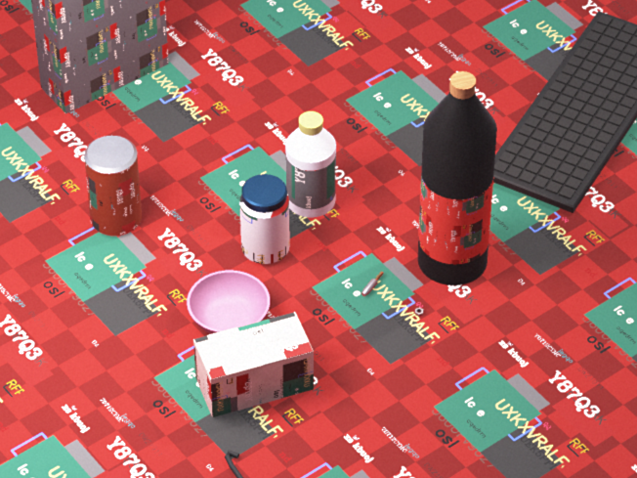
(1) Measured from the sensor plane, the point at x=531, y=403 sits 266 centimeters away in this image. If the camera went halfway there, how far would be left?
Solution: 133 centimeters
